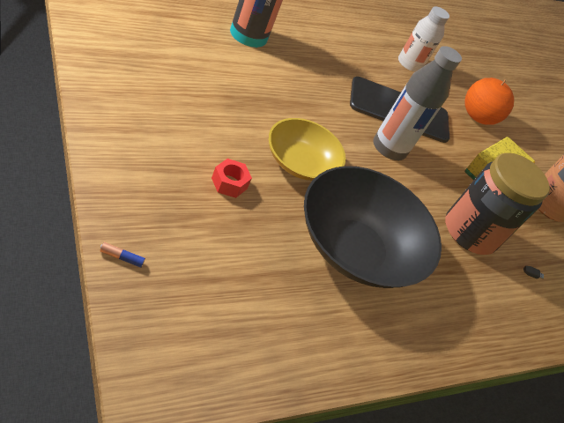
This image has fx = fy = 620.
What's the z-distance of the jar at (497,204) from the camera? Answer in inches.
28.7 inches
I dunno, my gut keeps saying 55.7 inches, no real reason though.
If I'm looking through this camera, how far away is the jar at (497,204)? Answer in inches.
28.7 inches
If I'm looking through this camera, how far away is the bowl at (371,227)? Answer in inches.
29.8 inches
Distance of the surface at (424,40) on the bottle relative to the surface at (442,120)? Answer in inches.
5.4 inches
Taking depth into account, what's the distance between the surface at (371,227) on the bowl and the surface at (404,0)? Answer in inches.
23.7 inches
